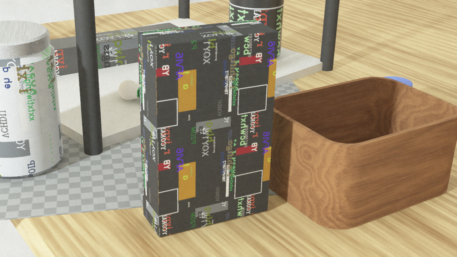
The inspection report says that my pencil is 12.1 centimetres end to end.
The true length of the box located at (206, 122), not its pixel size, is 17 centimetres.
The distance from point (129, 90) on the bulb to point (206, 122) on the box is 27.2 centimetres.
